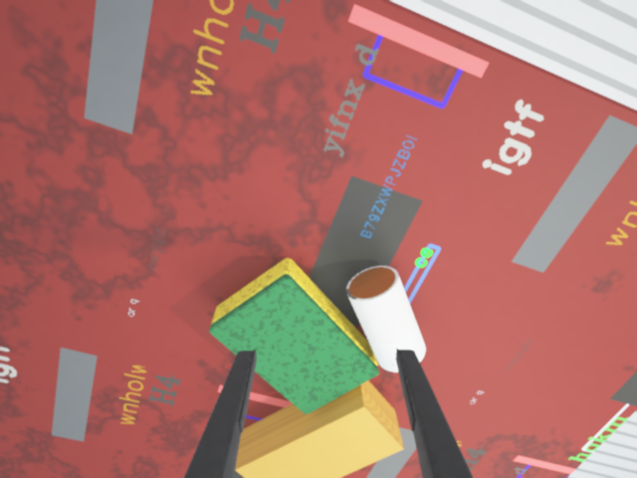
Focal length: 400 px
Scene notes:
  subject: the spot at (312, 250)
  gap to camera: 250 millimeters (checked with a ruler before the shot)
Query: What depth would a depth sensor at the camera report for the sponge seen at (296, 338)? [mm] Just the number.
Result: 249
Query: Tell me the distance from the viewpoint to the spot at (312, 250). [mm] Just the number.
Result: 250
